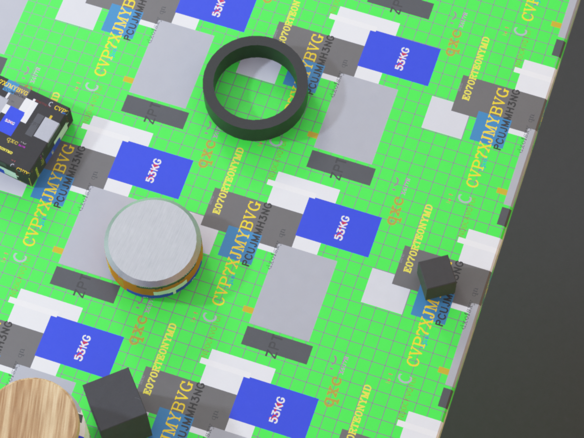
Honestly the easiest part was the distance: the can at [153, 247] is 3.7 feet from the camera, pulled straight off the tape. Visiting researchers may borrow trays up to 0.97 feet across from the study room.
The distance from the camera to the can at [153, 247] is 3.7 feet.
